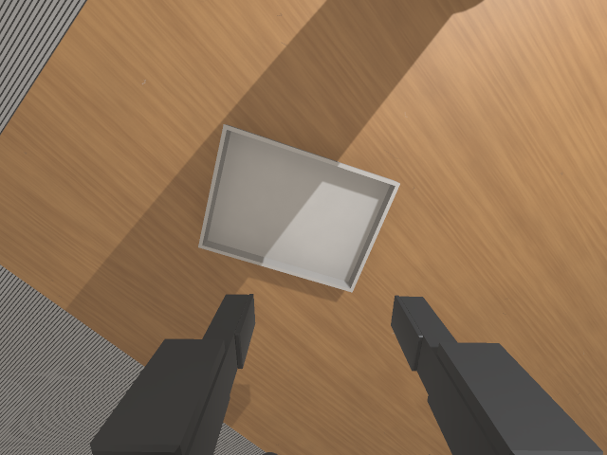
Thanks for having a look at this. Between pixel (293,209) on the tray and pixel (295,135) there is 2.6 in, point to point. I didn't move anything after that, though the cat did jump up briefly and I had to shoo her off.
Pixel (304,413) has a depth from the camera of 13 in.
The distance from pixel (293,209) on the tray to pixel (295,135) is 2.6 in.
